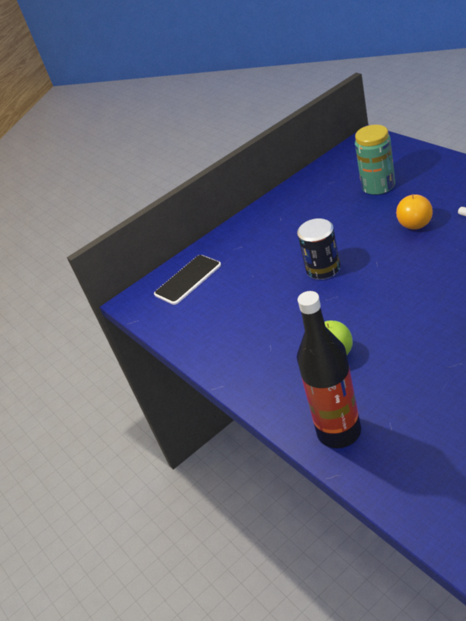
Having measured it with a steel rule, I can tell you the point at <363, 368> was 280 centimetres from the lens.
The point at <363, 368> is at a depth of 280 centimetres.
